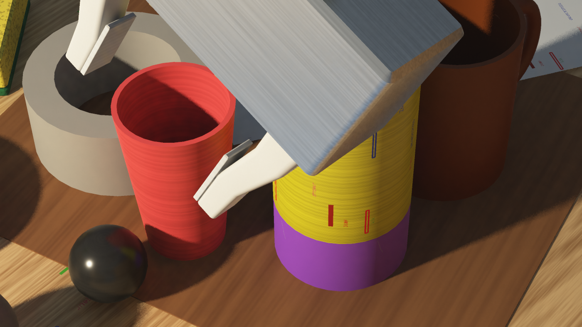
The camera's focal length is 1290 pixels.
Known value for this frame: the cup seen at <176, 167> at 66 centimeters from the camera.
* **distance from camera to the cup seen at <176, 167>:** 66 centimeters
